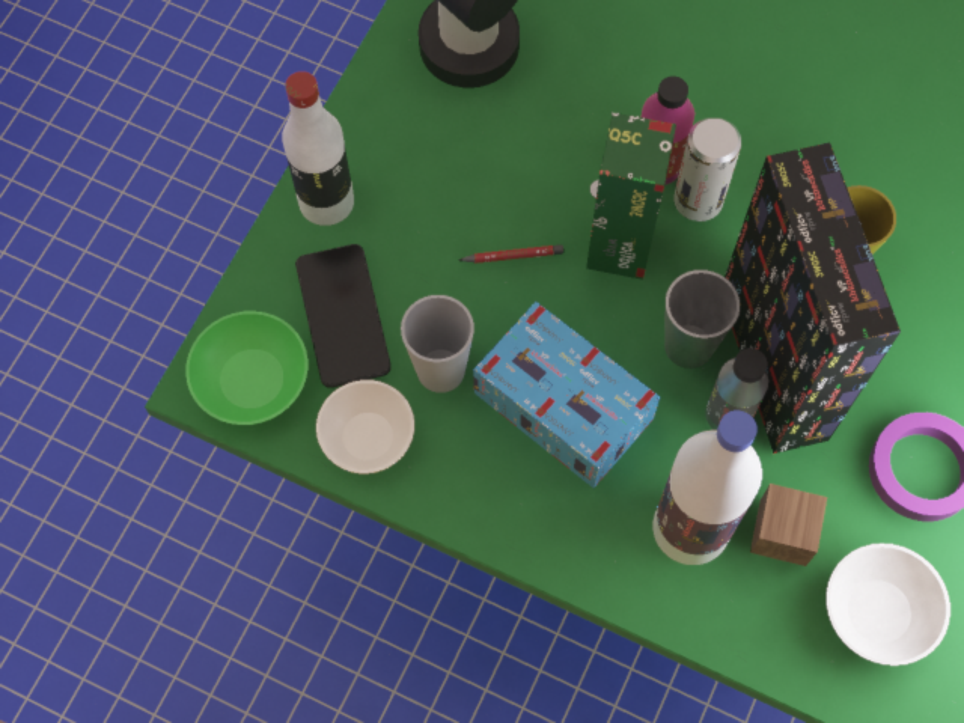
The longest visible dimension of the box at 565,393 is 16 cm.
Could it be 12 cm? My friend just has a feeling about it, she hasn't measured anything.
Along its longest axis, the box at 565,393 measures 16 cm.
